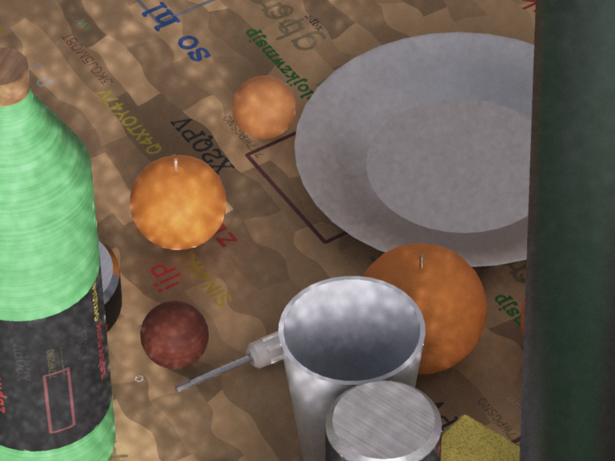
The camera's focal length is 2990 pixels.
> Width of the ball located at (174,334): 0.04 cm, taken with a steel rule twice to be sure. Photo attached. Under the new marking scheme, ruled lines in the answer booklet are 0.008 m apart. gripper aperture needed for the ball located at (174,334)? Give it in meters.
0.04 cm can't be right. It looks like about 0.04 m.
